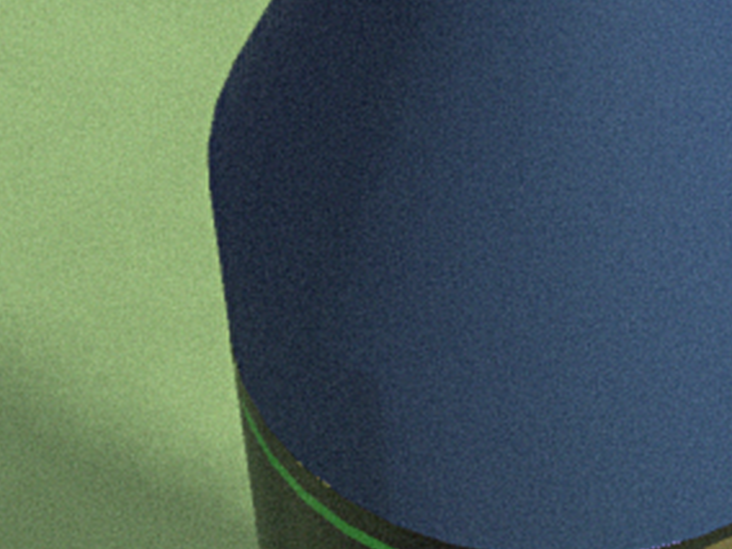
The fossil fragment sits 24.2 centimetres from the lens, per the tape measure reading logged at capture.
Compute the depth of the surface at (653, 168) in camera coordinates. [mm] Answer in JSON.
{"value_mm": 272}
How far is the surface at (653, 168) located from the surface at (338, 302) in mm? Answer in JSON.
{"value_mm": 32}
